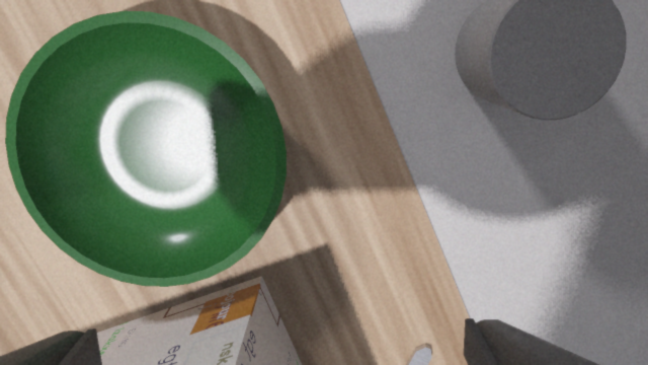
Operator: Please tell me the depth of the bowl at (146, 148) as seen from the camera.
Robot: 16.2cm from the camera.
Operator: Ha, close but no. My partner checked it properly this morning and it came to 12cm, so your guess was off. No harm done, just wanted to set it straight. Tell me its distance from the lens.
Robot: 12cm.
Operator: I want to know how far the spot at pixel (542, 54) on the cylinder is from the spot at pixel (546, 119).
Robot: 1.2cm
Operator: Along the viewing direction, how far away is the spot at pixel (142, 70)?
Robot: 11.4cm.
